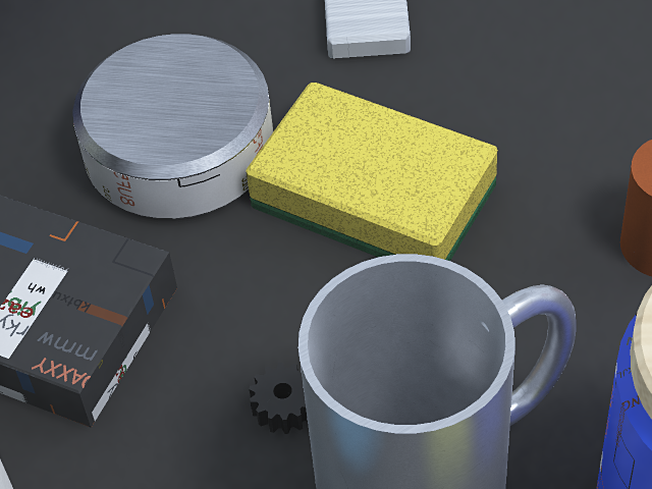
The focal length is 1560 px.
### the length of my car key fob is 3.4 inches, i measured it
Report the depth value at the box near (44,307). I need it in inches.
24.3 inches

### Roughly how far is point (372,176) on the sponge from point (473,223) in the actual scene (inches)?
1.9 inches

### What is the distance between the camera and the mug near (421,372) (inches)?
22.4 inches

